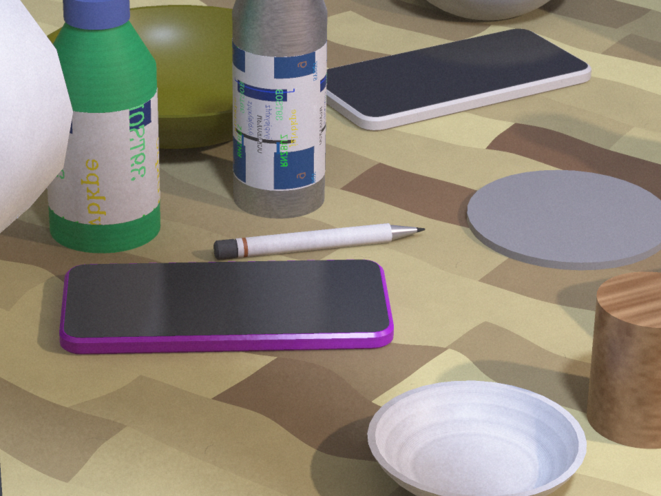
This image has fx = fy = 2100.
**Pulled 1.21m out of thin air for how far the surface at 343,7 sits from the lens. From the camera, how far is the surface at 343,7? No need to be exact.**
~1.25m.

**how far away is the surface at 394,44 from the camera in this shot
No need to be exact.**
~1.21m.

